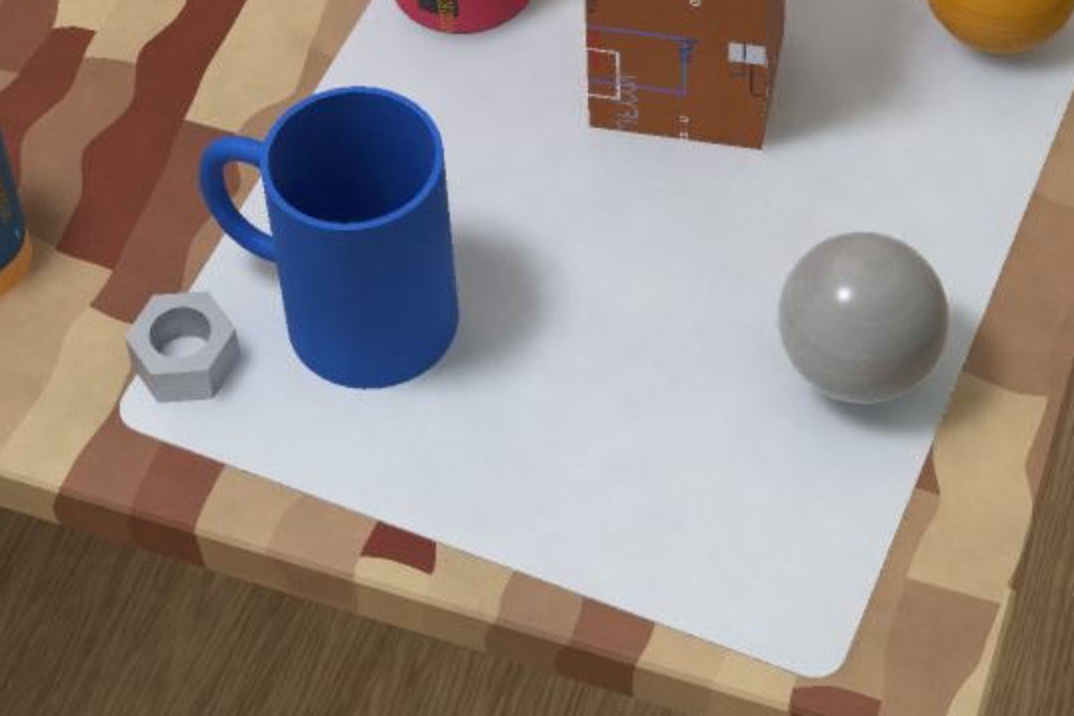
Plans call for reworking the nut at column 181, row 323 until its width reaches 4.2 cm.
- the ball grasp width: 6.5 cm.
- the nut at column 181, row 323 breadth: 4.3 cm.
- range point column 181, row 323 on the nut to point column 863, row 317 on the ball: 27.7 cm.
